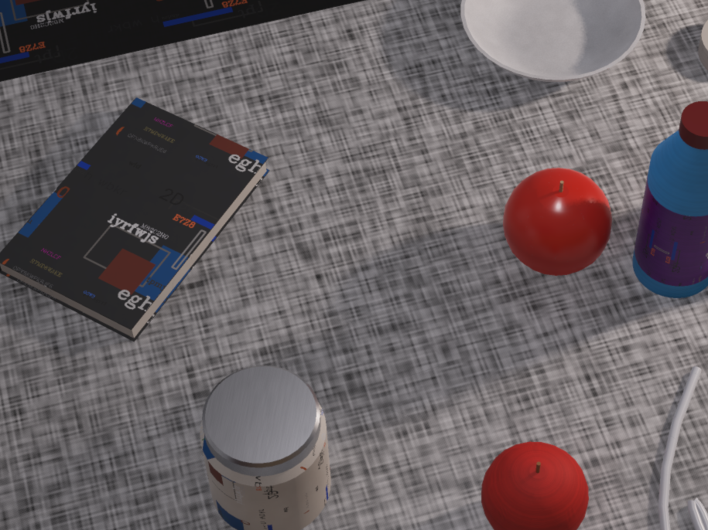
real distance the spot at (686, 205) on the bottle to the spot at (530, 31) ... 28.7 centimeters
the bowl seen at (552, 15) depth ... 135.2 centimeters
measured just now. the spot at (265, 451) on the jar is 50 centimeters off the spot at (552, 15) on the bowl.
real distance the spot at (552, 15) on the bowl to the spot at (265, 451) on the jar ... 50 centimeters
